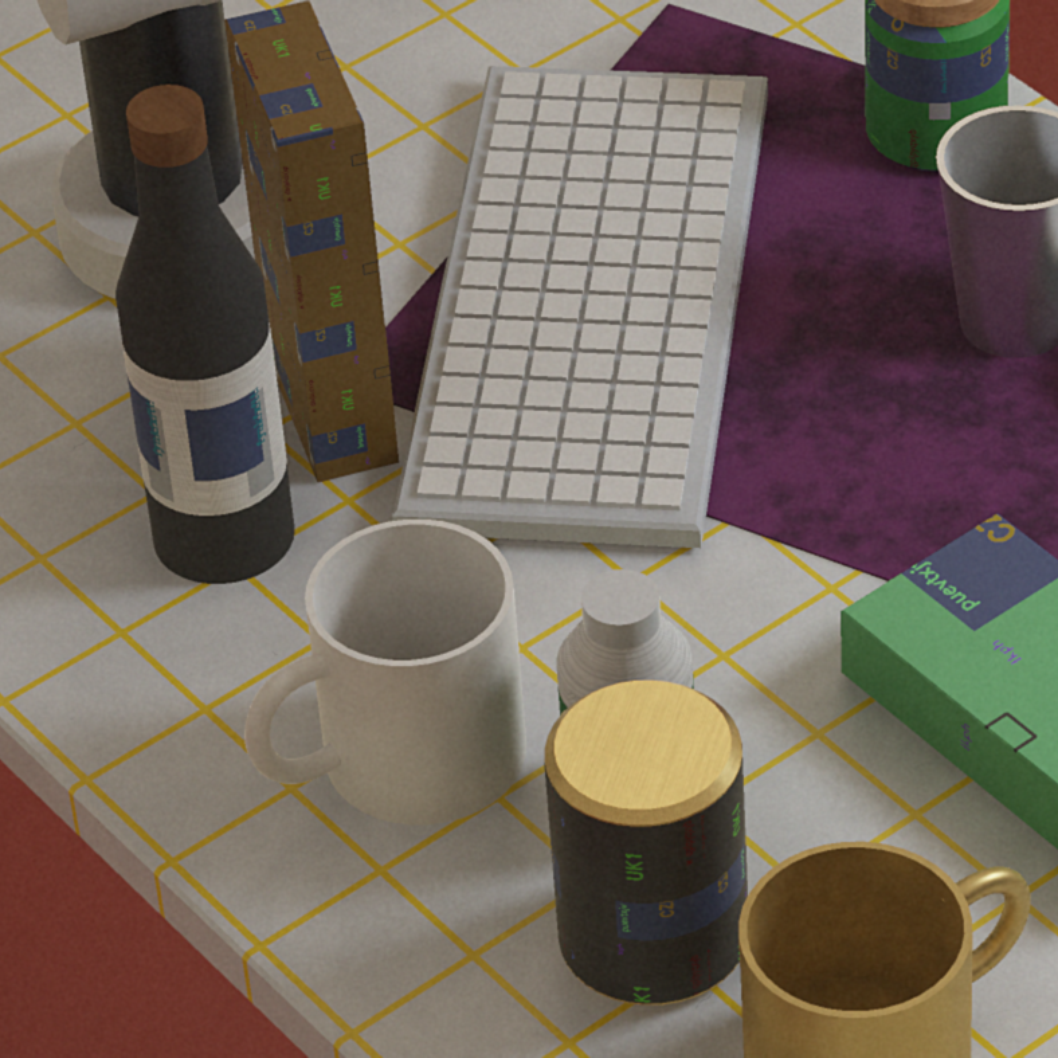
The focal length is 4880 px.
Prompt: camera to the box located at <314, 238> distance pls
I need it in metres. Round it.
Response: 2 m

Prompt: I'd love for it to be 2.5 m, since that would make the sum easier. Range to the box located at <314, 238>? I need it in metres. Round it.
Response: 2 m

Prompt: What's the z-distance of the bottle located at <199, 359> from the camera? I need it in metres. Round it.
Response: 2 m

